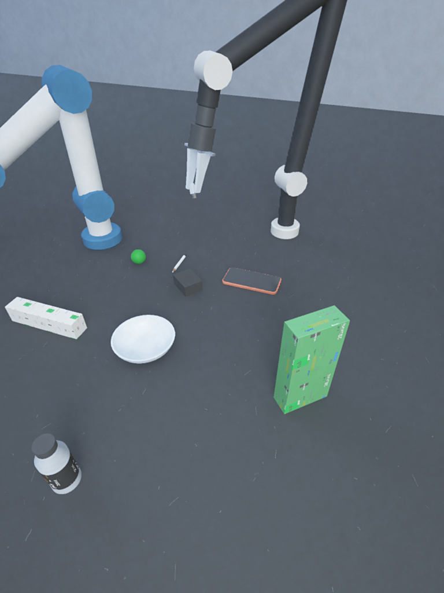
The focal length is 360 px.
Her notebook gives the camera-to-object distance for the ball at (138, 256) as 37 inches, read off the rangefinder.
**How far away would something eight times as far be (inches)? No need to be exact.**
296 inches

